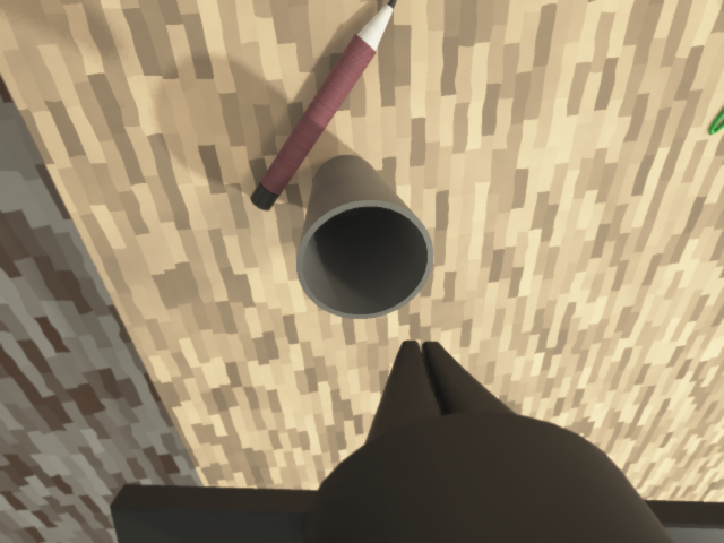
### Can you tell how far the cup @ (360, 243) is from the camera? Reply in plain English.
The camera is separated from the cup @ (360, 243) by 0.27 m.

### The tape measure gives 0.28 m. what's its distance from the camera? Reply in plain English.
Along the camera's viewing axis, the cup @ (360, 243) is 0.28 m out.

